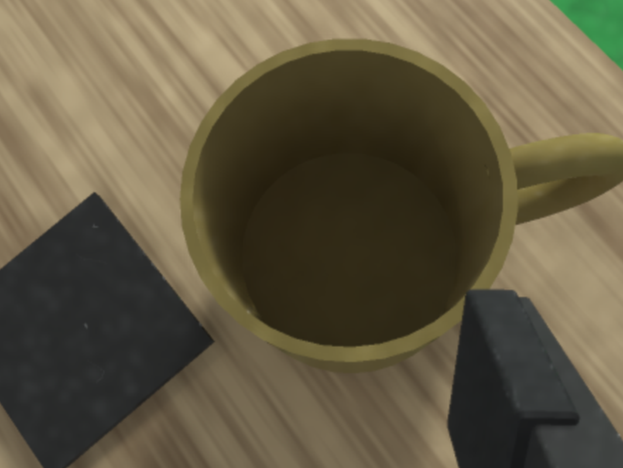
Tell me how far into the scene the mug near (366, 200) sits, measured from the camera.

approx. 9.3 in

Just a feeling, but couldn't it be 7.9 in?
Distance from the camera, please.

approx. 9.3 in

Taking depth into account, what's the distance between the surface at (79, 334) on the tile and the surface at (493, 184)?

approx. 5.5 in

